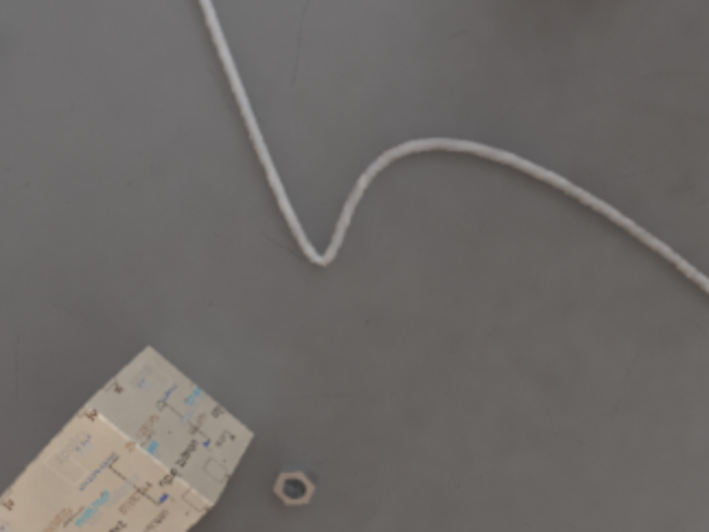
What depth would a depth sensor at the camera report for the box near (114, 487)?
10.8in.

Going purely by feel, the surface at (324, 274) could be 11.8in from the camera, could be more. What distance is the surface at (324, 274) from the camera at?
11.9in.

